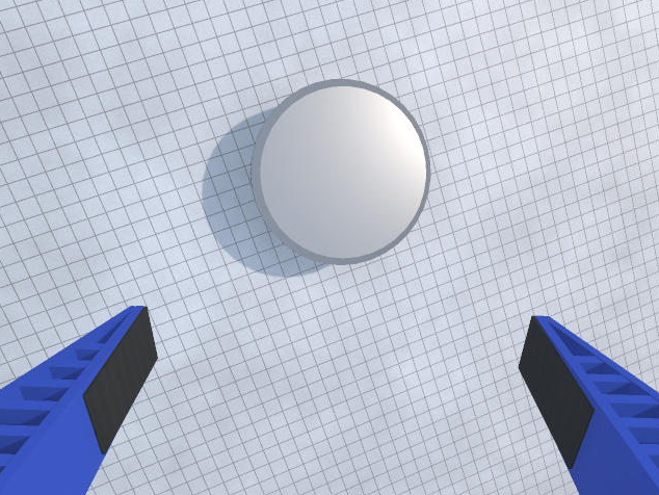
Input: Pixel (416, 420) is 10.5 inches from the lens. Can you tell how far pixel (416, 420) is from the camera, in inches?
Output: 10.5 inches
